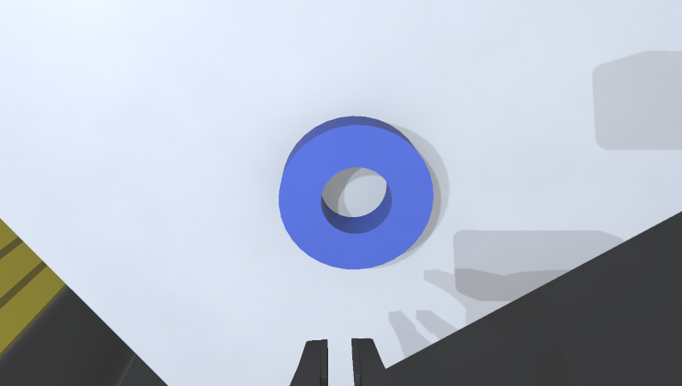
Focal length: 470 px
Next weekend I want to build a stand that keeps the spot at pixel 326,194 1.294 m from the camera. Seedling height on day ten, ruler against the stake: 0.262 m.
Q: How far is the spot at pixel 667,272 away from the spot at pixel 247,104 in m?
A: About 1.47 m.
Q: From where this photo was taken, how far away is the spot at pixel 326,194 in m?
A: About 0.23 m.
